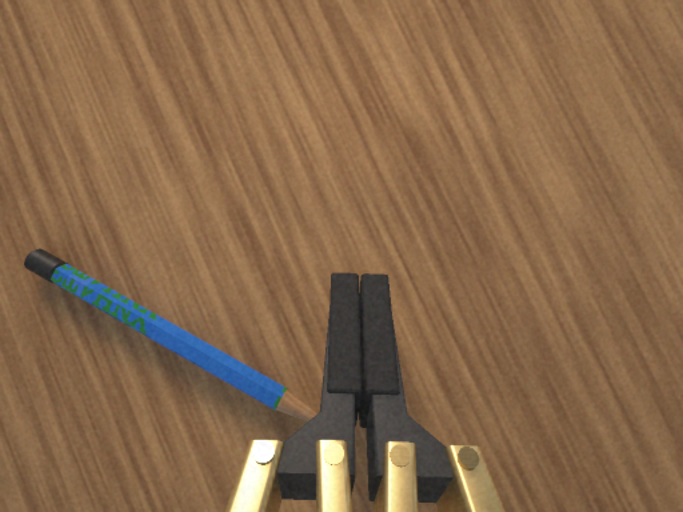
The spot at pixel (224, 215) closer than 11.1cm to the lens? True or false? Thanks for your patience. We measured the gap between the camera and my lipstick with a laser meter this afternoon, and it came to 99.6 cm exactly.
false

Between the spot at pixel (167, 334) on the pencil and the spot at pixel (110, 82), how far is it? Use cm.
about 10cm

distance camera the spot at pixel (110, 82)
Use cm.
about 16.1cm

